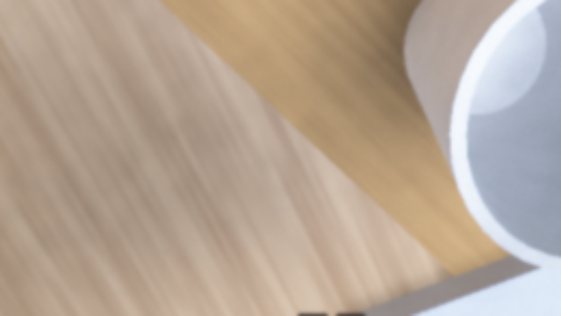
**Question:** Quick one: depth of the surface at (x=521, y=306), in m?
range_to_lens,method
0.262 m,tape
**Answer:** 0.262 m

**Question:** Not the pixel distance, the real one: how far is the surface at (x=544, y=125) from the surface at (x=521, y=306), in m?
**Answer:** 0.073 m

